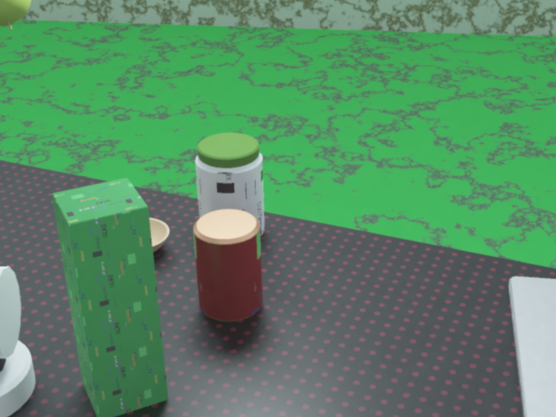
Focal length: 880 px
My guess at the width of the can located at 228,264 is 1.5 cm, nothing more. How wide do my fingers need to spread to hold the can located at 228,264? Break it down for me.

Distance from the camera ≈ 97.5 cm
Opposite edges: (196, 267), (261, 263)
Size in the image = √((261 - 196)² + (267 - 263)²) = 65 px
Physical size = distance from the camera · size in the image / focal length = 97.5 · 65 / 880 = 7.2 cm
